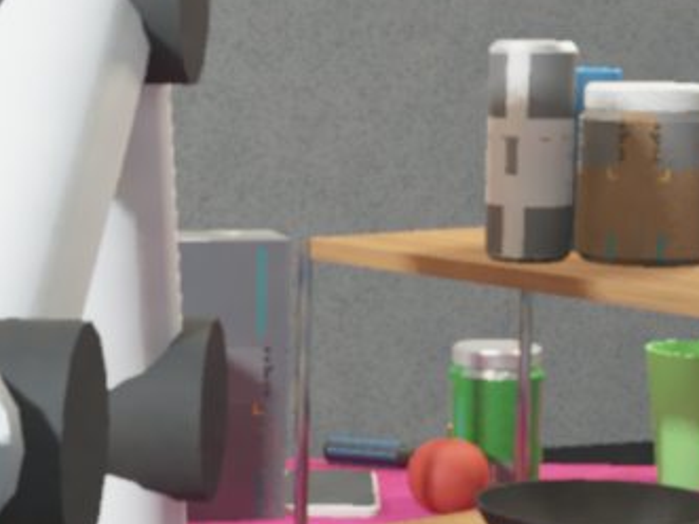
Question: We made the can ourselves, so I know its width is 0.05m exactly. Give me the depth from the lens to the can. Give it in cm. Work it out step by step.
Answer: Actual size ≈ 5.0 cm (as stated)
Edge pixels: (489, 151), (573, 153)
Size in pixels = √((573 − 489)² + (153 − 151)²) = 84 px
Focal length ≈ 2590 px
Depth = focal length × actual size ÷ size in pixels = 2590 × 5.0 ÷ 84 = 154.2 cm
